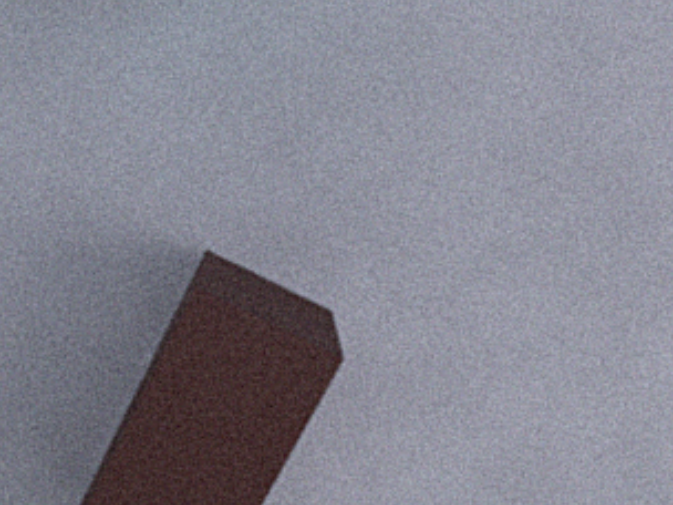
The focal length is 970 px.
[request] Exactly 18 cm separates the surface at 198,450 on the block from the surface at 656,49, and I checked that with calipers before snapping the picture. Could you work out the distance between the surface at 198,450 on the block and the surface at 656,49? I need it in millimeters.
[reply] 180
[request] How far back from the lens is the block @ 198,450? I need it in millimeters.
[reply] 271
